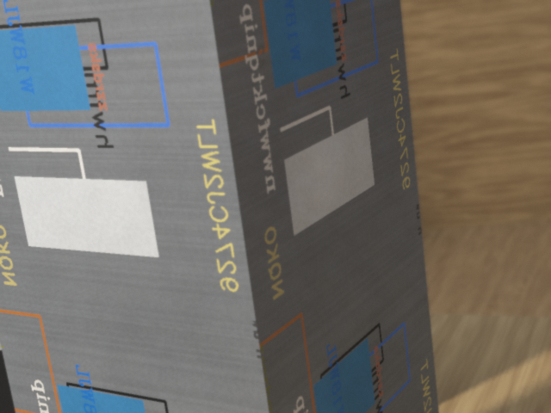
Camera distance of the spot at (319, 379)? Approx. 212 millimetres
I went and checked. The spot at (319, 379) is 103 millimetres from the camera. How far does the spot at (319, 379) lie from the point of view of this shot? 103 millimetres
